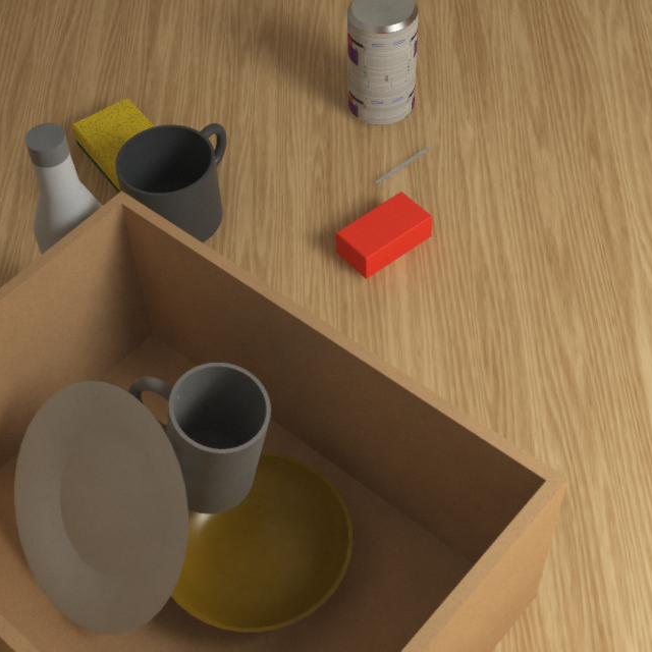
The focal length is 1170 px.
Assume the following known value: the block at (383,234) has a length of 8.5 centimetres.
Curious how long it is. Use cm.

8.5 centimeters

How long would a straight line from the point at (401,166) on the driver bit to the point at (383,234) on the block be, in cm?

approximately 11.5 centimeters

